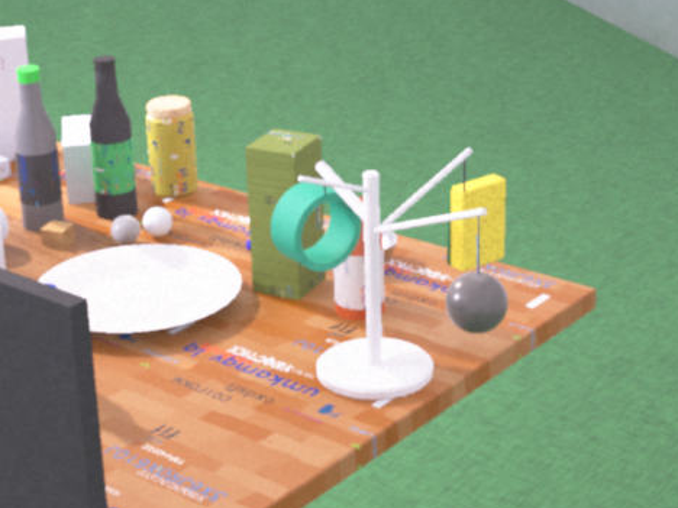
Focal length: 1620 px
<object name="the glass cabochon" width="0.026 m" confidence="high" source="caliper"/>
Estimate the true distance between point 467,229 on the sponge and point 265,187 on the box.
Close to 0.27 m.
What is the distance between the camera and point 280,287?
Depth: 2.03 m.
